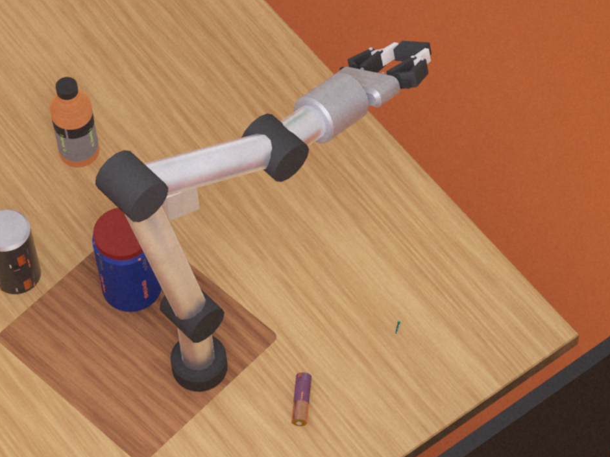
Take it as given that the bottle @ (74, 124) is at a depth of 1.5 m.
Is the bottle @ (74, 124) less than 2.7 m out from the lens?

Yes.

